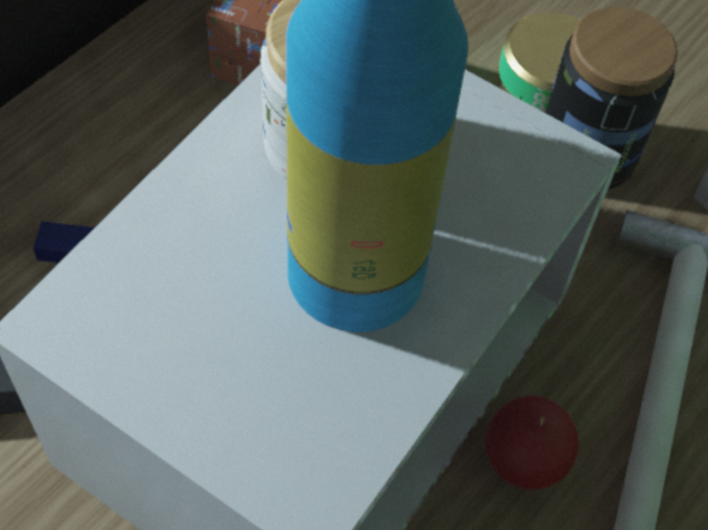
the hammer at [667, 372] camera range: 77.6 cm
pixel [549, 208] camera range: 66 cm
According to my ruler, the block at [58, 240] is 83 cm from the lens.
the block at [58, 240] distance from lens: 83 cm
